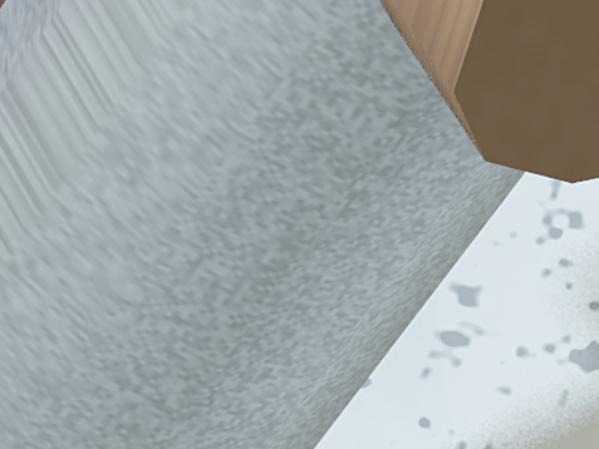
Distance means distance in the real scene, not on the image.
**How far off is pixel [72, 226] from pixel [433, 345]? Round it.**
approx. 29 cm

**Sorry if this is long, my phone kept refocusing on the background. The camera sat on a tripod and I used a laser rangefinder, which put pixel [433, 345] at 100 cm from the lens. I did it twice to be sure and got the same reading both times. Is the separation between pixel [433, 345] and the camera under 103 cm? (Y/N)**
Y

